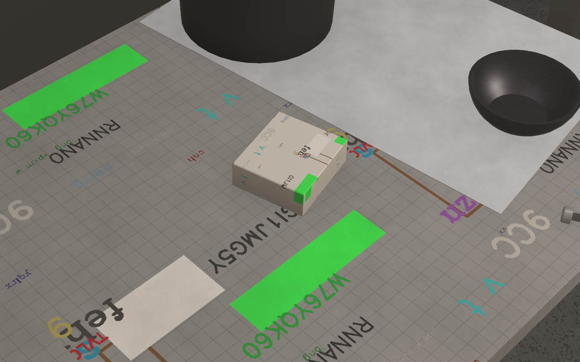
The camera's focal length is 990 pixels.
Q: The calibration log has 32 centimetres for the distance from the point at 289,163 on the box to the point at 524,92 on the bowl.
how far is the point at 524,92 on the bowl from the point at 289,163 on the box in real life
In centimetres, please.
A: 32 centimetres
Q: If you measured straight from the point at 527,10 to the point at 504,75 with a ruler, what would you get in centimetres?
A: 191.8 centimetres
